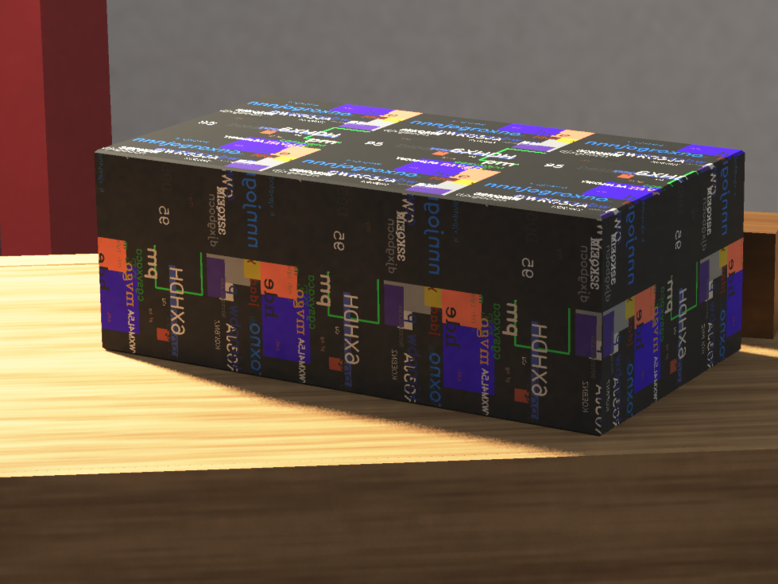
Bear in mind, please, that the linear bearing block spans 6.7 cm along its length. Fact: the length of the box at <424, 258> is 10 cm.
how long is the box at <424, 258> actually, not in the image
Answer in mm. 100 mm
